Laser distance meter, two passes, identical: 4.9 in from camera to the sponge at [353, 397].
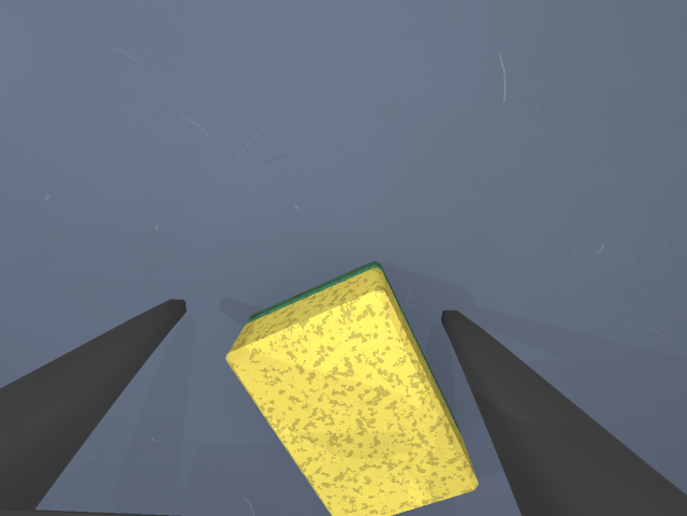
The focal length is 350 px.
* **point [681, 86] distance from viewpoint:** 4.6 in
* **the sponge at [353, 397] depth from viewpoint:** 4.9 in
